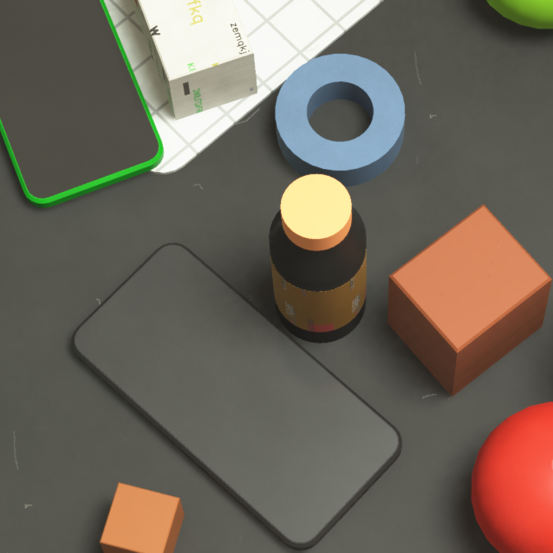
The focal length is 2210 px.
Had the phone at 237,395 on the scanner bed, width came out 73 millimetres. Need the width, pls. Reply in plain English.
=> The true width of the phone at 237,395 is 73 millimetres.
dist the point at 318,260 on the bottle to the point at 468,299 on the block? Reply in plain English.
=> Between the point at 318,260 on the bottle and the point at 468,299 on the block, the distance is 71 millimetres.
